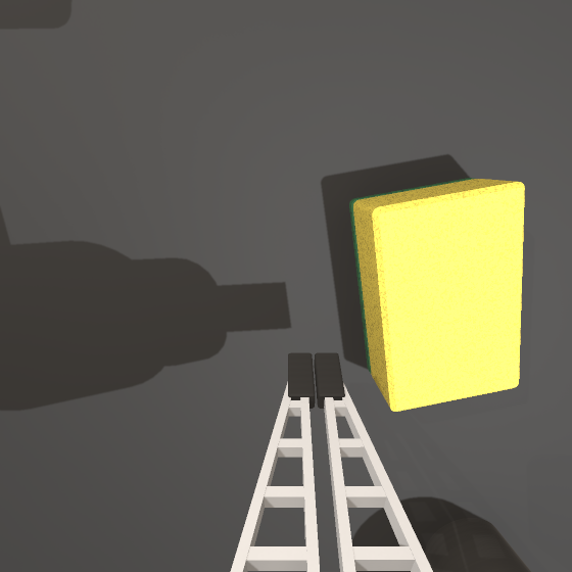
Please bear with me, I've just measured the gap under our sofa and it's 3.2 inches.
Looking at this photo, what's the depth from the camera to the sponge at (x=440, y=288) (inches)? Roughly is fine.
6
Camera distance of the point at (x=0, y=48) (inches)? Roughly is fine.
6
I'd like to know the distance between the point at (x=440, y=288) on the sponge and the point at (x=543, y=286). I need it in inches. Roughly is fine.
3
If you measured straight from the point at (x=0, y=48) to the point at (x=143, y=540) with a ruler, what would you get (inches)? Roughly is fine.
10
